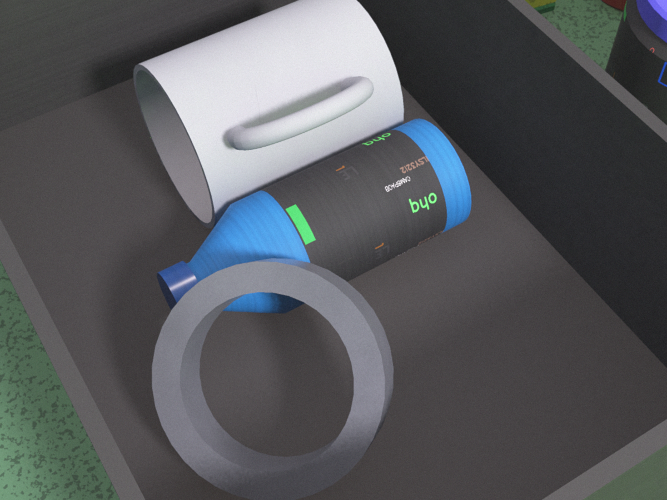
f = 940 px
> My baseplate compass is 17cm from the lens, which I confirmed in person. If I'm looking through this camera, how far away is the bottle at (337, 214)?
around 44.1cm
